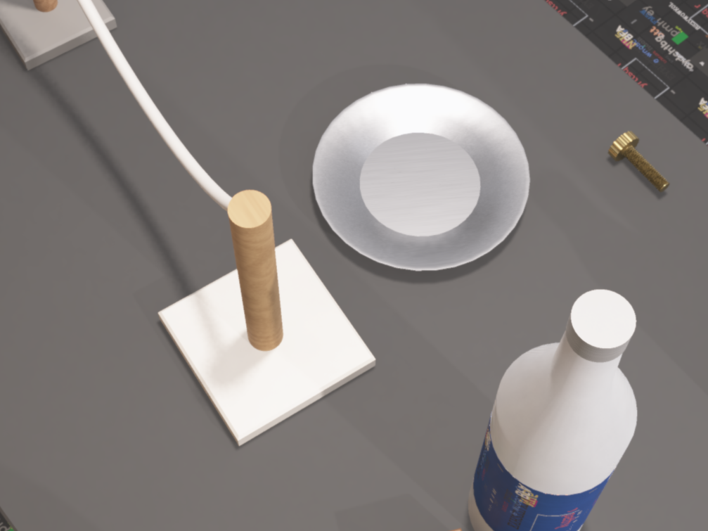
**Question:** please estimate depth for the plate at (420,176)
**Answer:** 99.7 cm

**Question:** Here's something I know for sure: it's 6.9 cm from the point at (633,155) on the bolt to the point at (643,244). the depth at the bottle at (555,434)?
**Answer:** 69.1 cm

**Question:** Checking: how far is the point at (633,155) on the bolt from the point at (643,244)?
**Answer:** 6.9 cm

